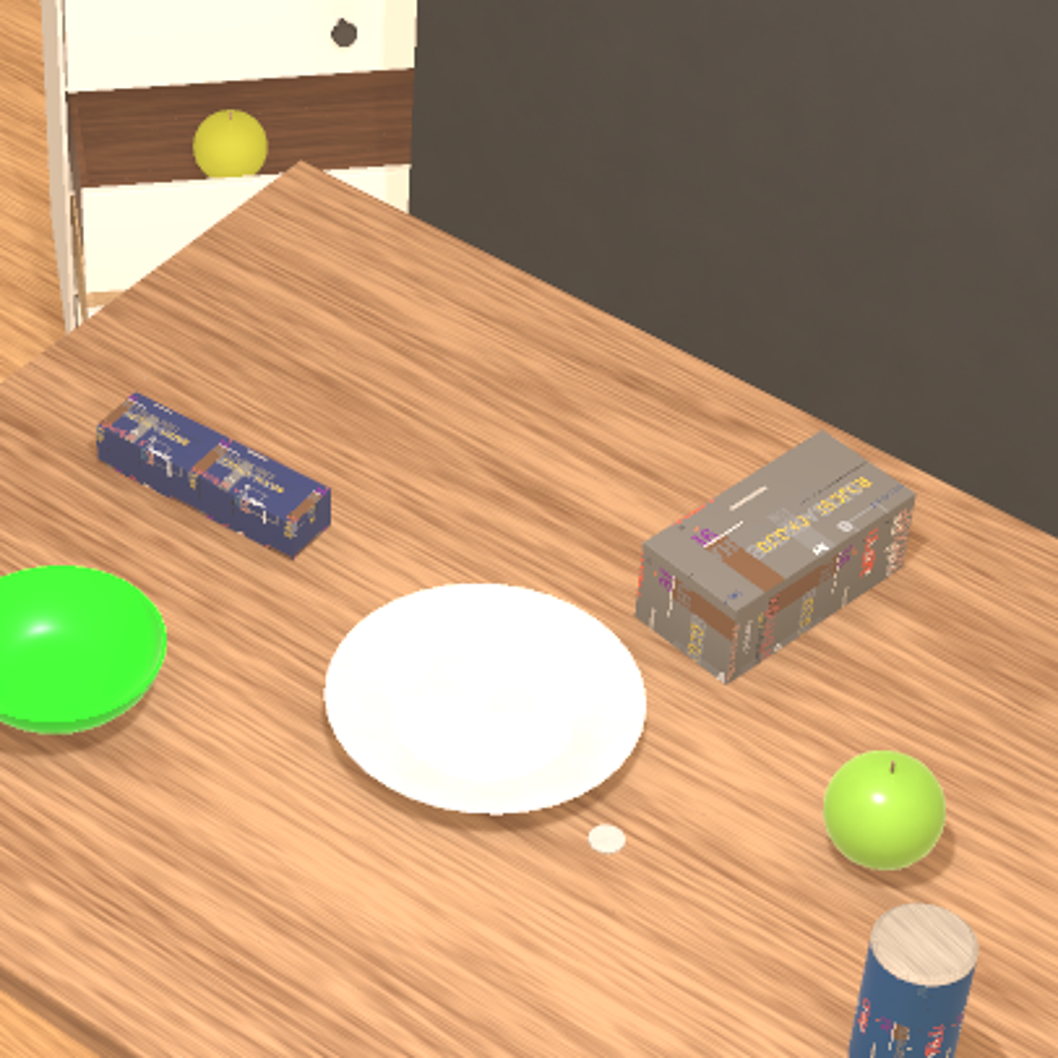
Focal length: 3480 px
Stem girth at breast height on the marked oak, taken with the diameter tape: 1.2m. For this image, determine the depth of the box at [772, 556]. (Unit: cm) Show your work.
Actual size ≈ 20.4 cm
Endpoints: (657, 632), (889, 477)
Size in pixels = √((889 − 657)² + (632 − 477)²) = 279 px
Distance = focal length × actual size / size in pixels = 3480 × 20.4 / 279 = 254.5 cm
